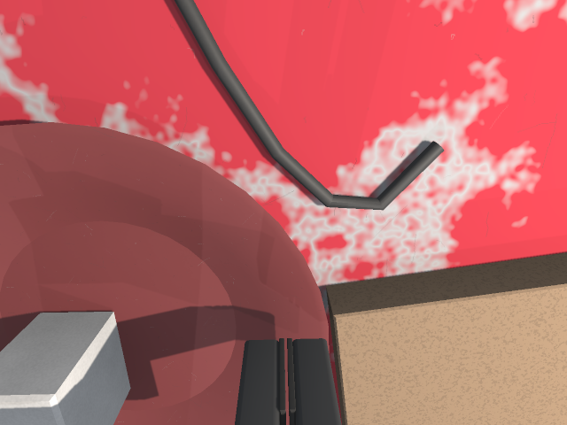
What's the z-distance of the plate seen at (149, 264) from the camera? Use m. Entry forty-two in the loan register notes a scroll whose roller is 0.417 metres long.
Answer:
0.132 metres.
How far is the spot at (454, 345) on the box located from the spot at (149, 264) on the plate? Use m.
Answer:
0.122 metres.
